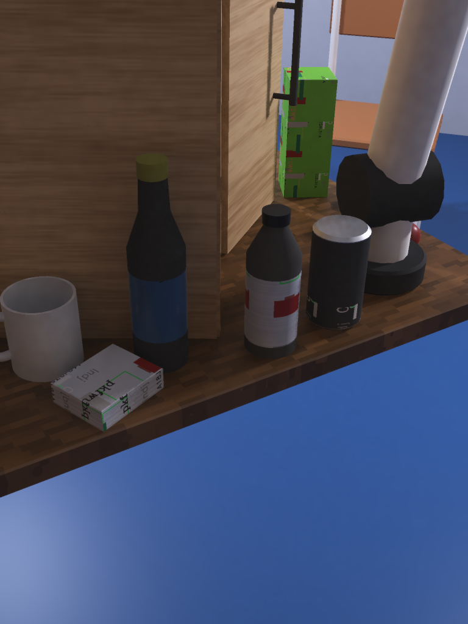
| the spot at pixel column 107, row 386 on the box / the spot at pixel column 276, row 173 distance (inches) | 26 |
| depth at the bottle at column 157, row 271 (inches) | 28.4 |
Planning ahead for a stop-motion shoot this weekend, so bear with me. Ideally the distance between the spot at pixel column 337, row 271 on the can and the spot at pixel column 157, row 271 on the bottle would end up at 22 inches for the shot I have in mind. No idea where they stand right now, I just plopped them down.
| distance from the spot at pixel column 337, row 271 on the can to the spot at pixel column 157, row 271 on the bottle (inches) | 8.4 |
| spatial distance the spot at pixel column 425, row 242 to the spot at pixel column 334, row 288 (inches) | 11.4 |
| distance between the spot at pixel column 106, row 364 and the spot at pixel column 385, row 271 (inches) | 14.6 |
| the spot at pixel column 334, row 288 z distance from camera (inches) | 32.7 |
